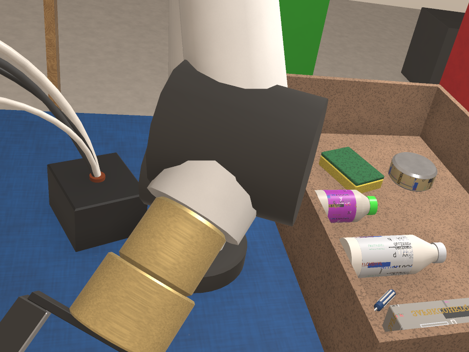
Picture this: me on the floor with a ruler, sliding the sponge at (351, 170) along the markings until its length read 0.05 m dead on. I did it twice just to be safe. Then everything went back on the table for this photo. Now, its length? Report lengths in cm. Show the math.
Real size = 5.0 cm (from the question)
There's nothing to calculate: the length is 5.0 cm.
